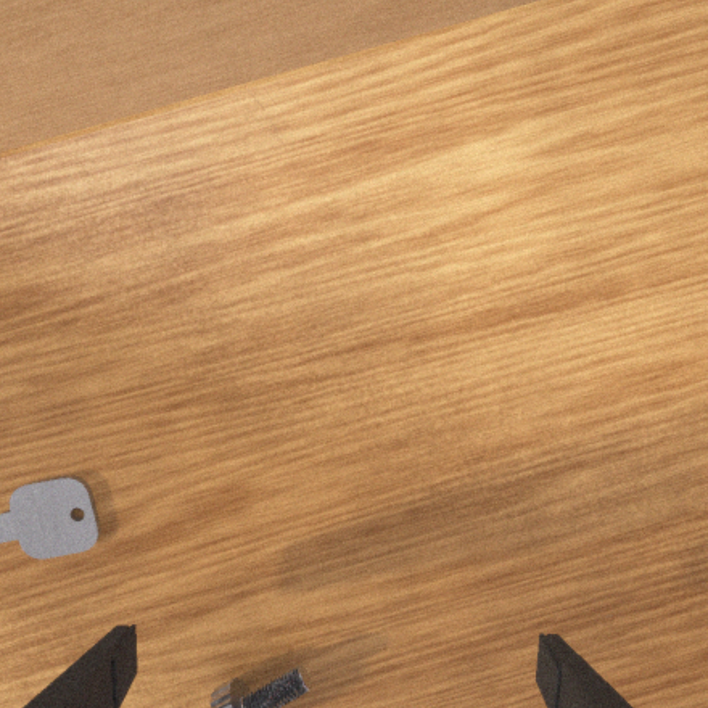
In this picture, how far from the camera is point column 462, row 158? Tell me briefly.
Maybe 7.1 in.
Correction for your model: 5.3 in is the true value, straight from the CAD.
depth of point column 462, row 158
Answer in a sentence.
You said it's 5.3 in.
